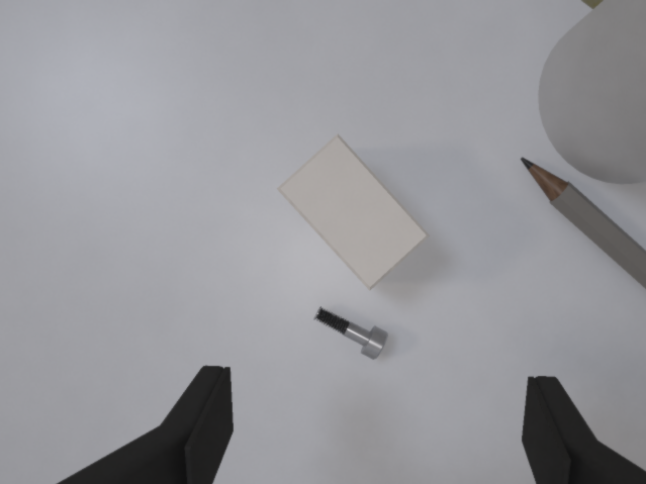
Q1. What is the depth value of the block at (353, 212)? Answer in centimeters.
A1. It's roughly 20.5 cm from the lens.

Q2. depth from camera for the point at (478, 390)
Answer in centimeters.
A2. The point at (478, 390) sits about 24.4 cm away.

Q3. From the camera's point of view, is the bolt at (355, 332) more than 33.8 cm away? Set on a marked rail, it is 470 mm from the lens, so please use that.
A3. yes

